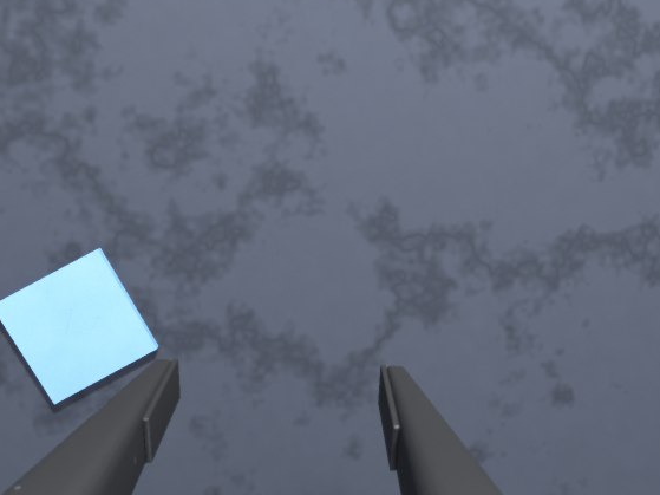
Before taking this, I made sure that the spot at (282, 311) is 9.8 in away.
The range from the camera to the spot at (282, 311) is 9.8 in.
